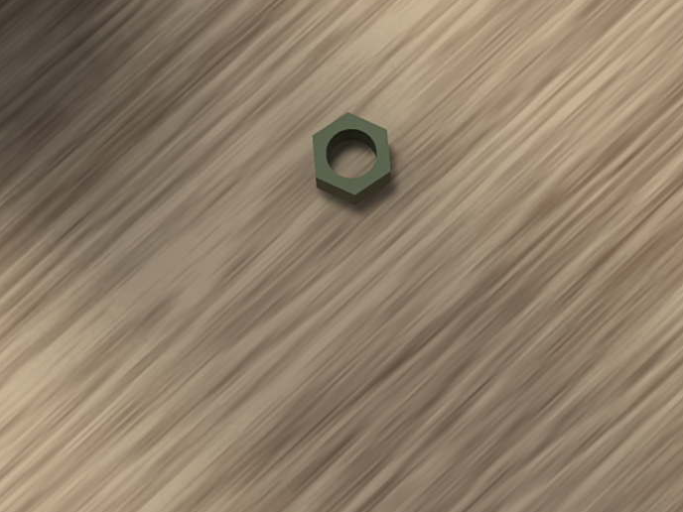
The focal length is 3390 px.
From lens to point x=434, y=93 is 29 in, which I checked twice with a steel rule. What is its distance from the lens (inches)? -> 29 in.
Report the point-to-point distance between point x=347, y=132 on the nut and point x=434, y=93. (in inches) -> 0.9 in.
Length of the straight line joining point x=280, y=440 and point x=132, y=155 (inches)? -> 2.8 in.
